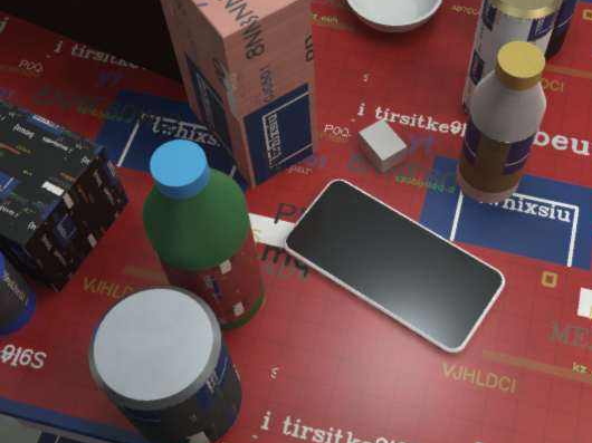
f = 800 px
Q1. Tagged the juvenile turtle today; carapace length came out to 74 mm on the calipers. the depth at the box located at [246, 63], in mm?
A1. Approximately 503 mm.

